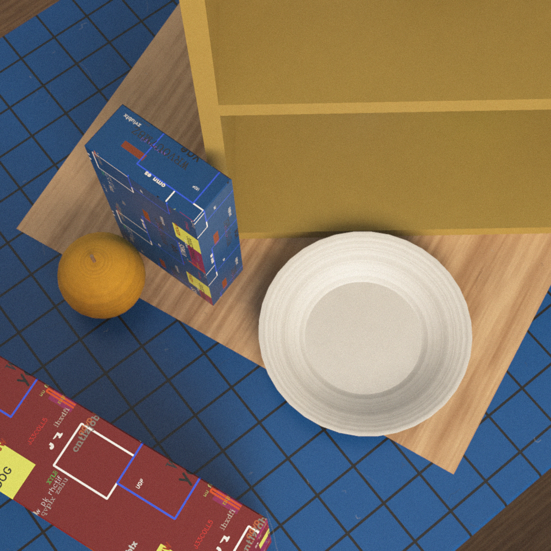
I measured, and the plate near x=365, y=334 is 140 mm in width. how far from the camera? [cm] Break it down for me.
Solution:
Physical span = 14.0 cm (from the question)
Endpoints: (259, 330), (472, 336)
Span in the image = √((472 - 259)² + (336 - 330)²) = 213 px
Focal length ≈ 970 px
Depth = focal length · physical span / span in the image = 970 · 14.0 / 213 = 63.8 cm
